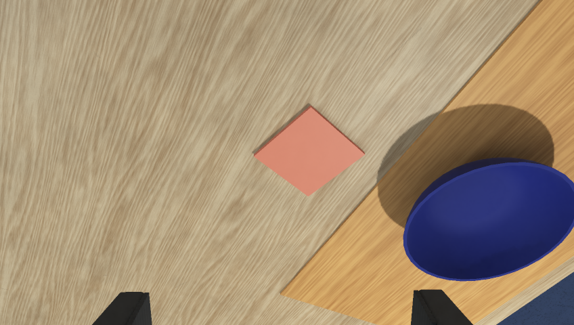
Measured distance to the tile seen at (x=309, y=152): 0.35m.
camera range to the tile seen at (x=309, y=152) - 0.35m
